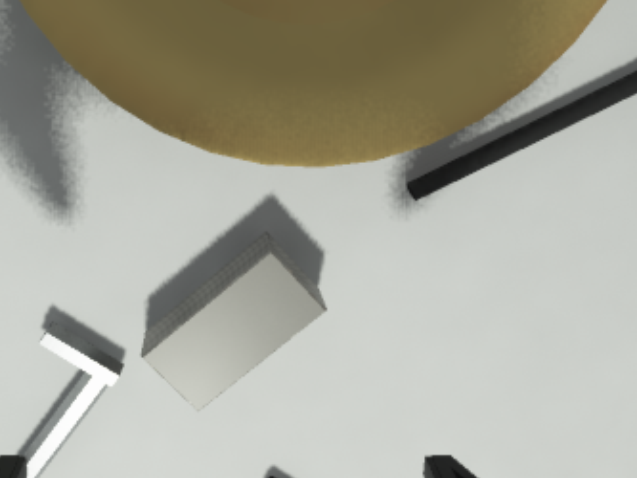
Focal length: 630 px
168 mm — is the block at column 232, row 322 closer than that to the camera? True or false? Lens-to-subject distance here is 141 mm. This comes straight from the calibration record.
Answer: True
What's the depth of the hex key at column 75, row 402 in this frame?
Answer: The depth is 149 mm.
